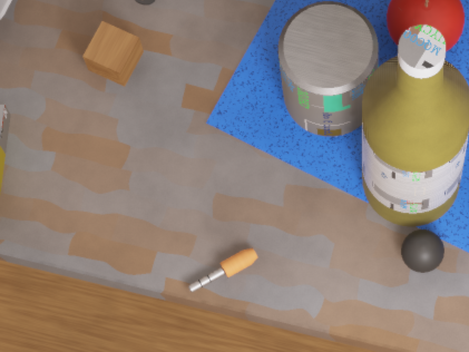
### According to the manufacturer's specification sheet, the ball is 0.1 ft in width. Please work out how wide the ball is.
0.1 ft

